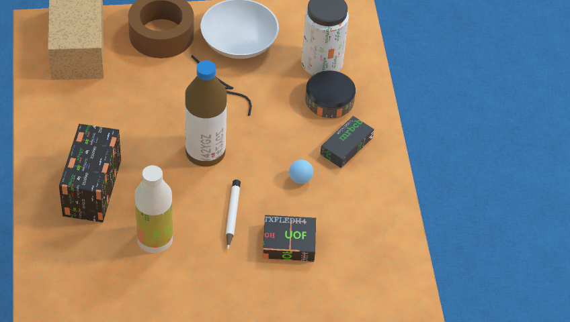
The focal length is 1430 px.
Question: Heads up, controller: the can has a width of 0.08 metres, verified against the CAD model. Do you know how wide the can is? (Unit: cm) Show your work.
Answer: Physical size: about 8.0 cm (from the question)
So the width is 8.0 cm.
